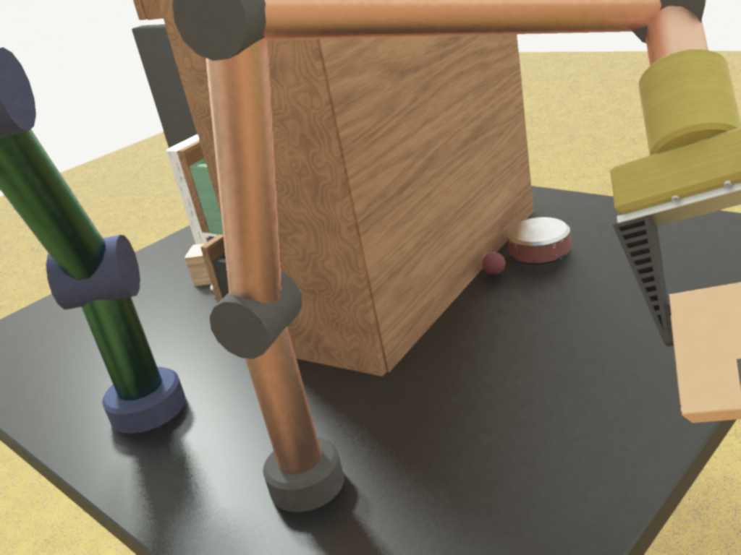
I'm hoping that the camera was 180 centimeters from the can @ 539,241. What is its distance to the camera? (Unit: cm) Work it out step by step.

Actual size ≈ 8.3 cm
Endpoints: (508, 241), (570, 241)
Size in the image = 570 − 508 = 62 px
Focal length ≈ 760 px
Distance from the camera = focal length × actual size ÷ size in the image = 760 × 8.3 ÷ 62 = 101.7 cm
